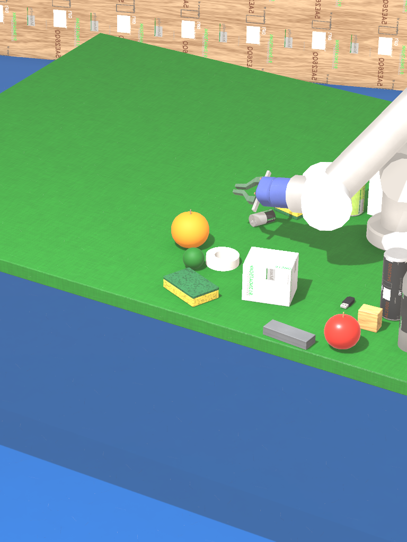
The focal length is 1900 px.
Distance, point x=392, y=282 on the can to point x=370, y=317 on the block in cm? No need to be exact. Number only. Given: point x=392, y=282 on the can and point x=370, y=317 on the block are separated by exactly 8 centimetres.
8

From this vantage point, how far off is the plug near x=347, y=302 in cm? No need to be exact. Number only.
367

